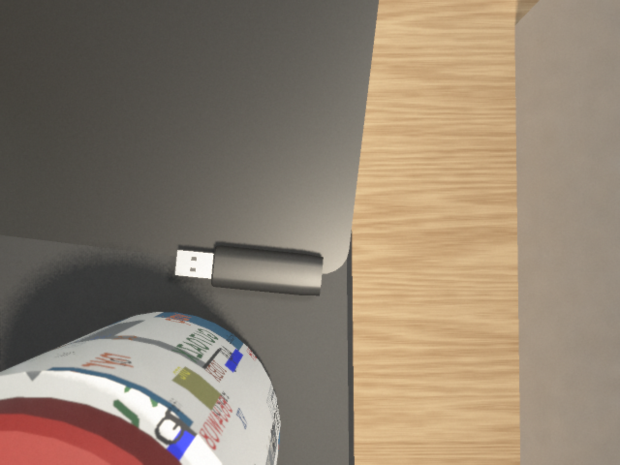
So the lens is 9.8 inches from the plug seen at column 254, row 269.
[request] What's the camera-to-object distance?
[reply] 9.8 inches.
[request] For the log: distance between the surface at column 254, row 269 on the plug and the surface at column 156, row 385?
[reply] 4 inches
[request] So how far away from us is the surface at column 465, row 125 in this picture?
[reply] Depth: 50 inches.
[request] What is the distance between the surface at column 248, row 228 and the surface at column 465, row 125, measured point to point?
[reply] Straight line: 42.3 inches.
